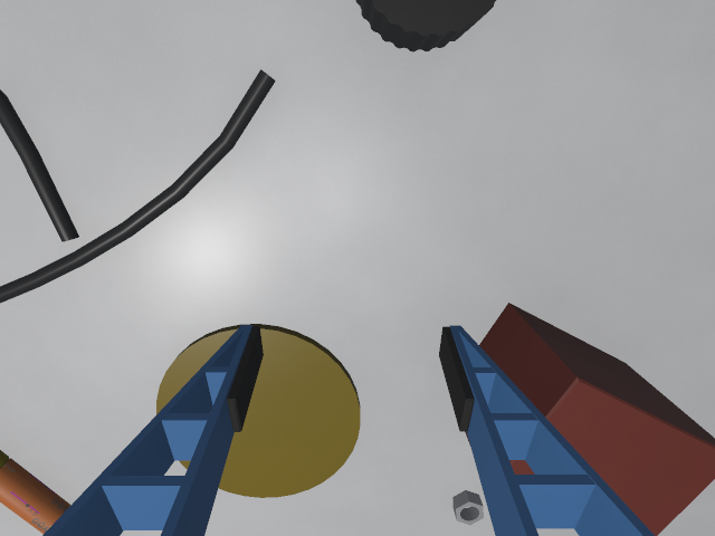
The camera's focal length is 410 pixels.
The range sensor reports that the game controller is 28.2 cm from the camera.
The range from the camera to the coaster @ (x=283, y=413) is 17.6 cm.
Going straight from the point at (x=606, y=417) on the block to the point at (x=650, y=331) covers 7.5 cm.
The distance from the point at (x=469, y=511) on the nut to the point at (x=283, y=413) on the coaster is 10.5 cm.
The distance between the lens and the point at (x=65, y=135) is 14.4 cm.
